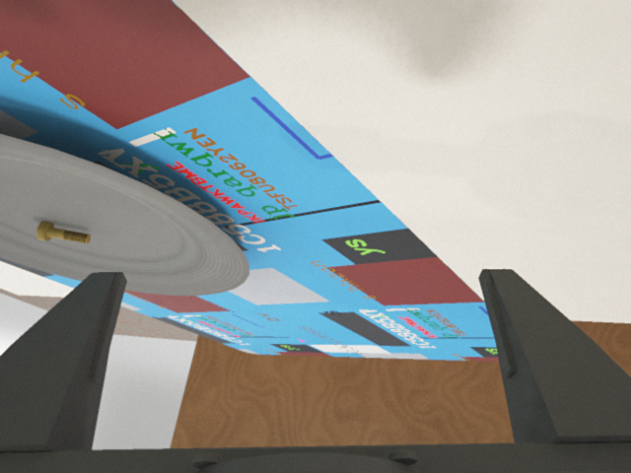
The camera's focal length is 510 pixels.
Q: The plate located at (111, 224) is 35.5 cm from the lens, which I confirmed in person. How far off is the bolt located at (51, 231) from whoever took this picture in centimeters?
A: 36.6 cm.
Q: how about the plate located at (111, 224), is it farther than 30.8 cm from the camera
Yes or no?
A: Yes
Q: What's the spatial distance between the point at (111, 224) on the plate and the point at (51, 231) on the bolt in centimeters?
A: Straight line: 4.9 cm.
